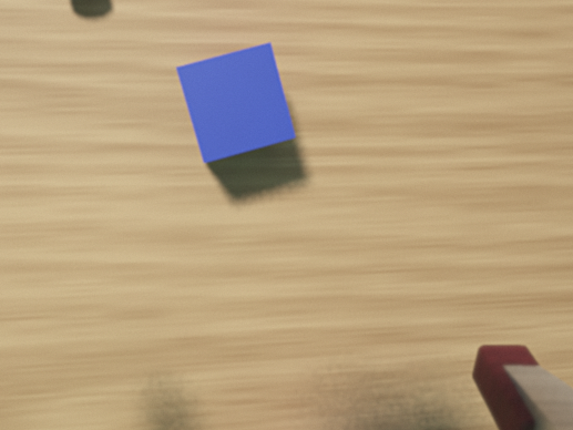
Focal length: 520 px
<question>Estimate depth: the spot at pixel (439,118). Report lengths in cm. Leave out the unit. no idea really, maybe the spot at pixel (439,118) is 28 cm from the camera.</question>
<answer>21.1</answer>
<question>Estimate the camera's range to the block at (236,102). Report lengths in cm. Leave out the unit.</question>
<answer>16.6</answer>
